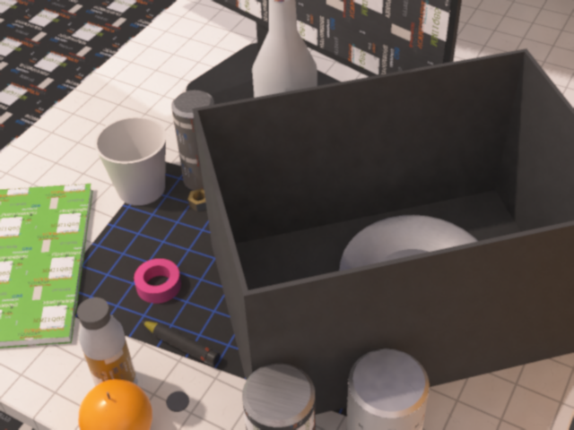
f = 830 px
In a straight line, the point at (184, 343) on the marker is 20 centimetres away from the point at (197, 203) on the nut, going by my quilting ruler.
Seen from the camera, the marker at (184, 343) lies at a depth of 83 centimetres.
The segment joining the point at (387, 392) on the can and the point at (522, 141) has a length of 35 centimetres.
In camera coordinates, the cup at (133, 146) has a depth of 101 centimetres.
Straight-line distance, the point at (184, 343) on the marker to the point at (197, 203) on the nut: 20 centimetres.
